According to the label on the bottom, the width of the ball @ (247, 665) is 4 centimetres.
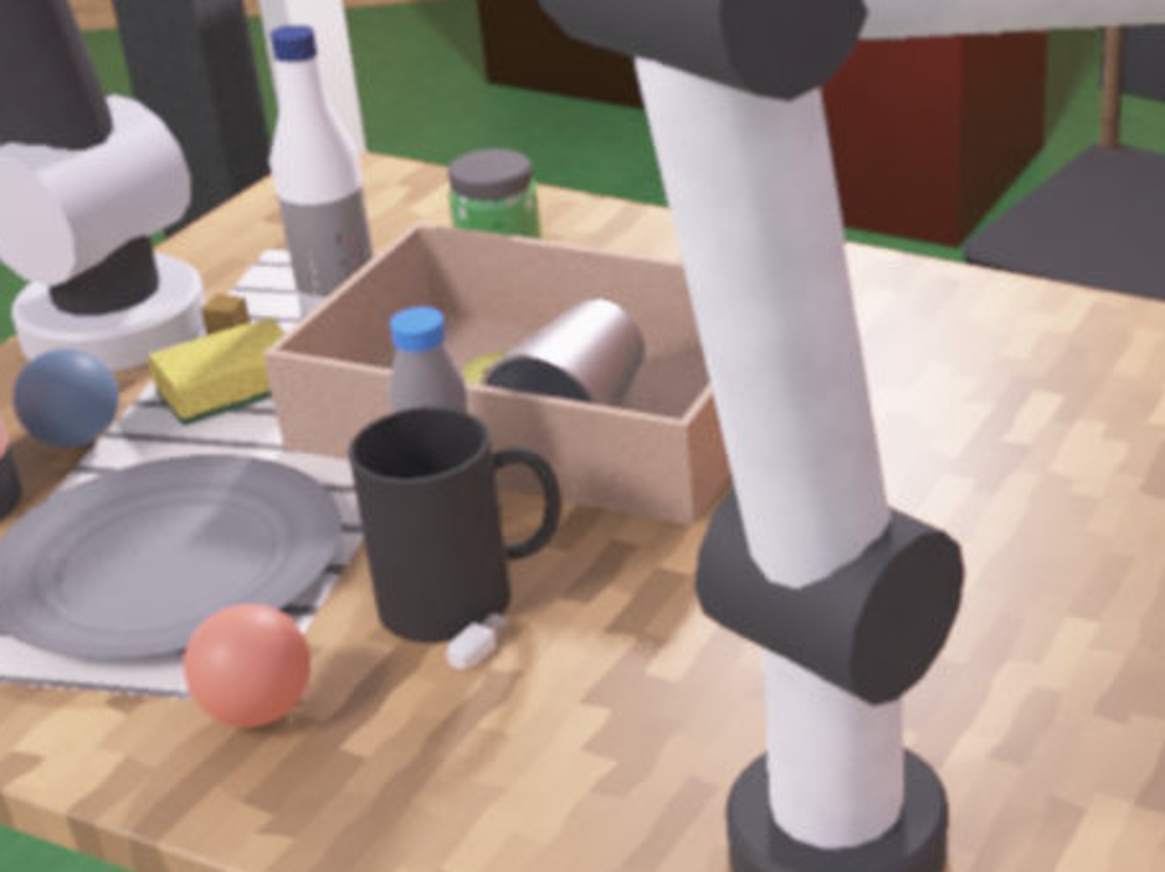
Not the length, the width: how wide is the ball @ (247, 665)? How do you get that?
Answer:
Real size ≈ 4.0 cm (as stated)
No estimate is needed, so the answer is 4.0 cm.
